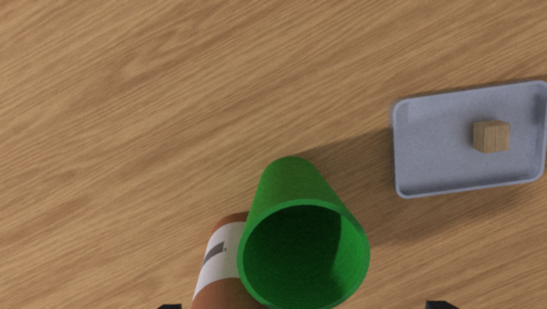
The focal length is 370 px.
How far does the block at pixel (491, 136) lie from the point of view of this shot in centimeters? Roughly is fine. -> 25 cm
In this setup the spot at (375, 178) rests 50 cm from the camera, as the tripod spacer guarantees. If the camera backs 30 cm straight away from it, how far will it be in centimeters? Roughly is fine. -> 80 cm
